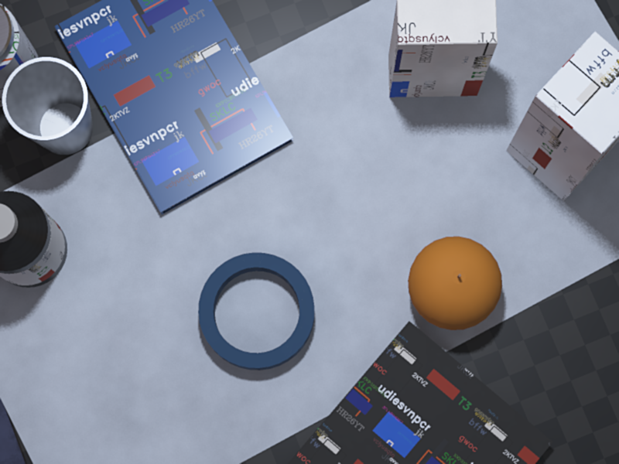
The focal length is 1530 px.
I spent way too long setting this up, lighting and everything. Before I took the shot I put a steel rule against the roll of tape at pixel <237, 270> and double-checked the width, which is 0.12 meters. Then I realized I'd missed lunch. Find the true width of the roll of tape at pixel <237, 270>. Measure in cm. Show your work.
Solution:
Actual size ≈ 12.0 cm (from the question)
There's nothing to calculate: the width is 12.0 cm.
